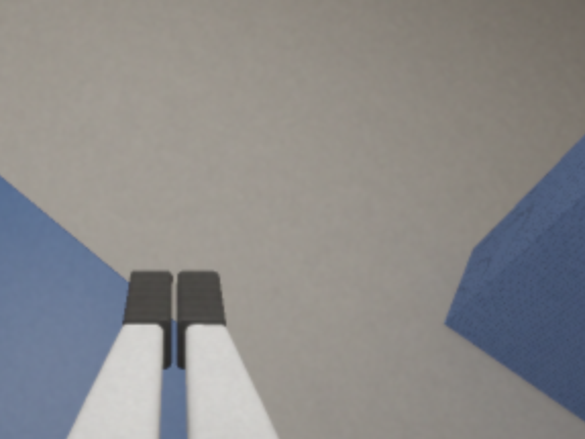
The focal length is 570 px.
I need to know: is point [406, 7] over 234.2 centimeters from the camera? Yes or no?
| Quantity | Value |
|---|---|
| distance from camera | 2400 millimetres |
Yes

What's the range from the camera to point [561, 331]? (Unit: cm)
129.4 centimeters

